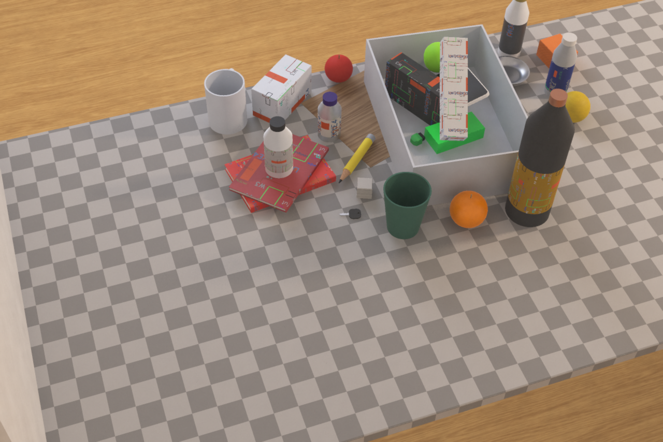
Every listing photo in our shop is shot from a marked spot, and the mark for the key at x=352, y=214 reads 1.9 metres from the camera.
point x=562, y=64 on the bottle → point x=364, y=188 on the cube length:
0.53 metres
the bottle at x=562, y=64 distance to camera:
2.05 metres
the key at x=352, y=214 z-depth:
1.9 metres
